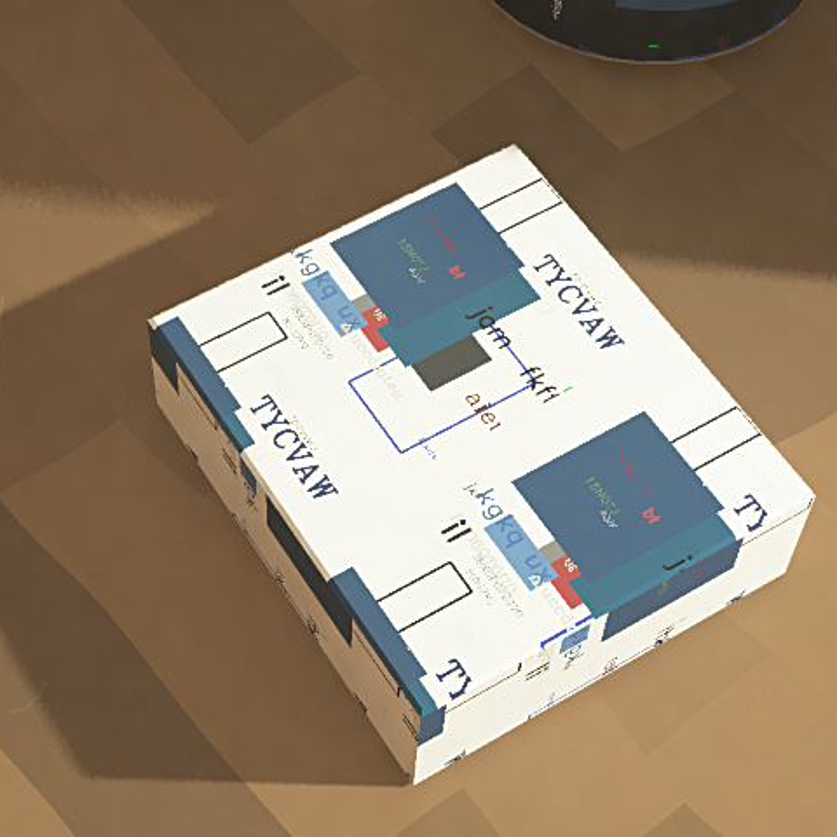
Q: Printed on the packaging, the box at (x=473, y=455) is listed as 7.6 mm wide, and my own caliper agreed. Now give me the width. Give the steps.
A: 7.6 mm can't be right, so I'll go by the picture.
Depth ≈ 33.9 cm
Opposite edges: (274, 574), (659, 316)
Size in the image = √((659 - 274)² + (574 - 316)²) = 463 px
Focal length ≈ 2070 px
Real size = depth × size in the image / focal length = 33.9 × 463 / 2070 = 7.6 cm
